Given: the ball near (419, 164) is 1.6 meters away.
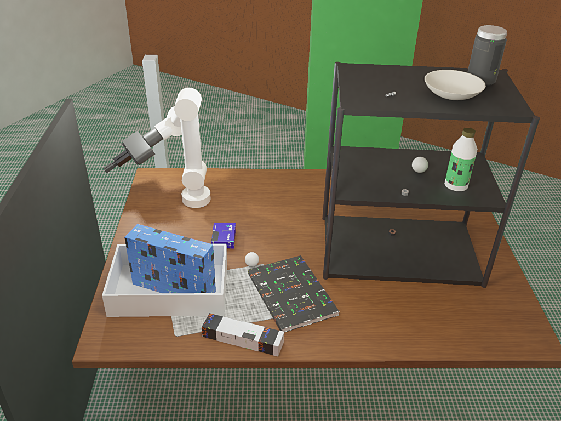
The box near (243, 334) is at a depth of 1.44 meters.
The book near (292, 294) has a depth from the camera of 1.59 meters.
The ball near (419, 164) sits 1.6 meters from the camera.
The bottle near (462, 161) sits 1.51 meters from the camera.
